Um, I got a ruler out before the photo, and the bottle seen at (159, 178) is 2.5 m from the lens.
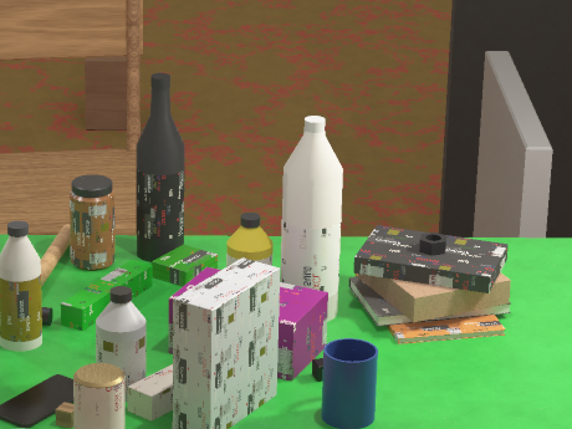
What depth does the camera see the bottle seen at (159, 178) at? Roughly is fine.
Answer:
2.5 m
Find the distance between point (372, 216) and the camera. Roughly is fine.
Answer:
4 m
